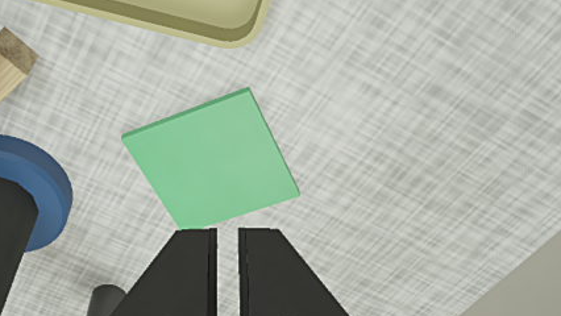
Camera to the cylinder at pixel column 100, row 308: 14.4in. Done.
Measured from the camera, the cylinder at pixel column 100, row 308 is 14.4in away.
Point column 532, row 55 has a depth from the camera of 12in.
